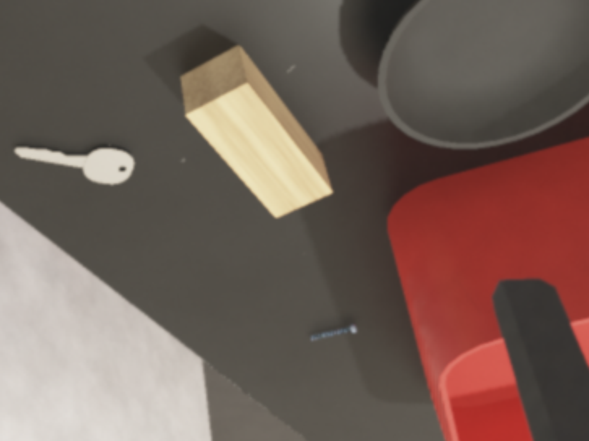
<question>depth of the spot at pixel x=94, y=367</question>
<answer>93.6 centimetres</answer>
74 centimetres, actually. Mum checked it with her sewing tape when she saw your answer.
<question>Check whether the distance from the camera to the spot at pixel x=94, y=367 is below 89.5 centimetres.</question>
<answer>yes</answer>
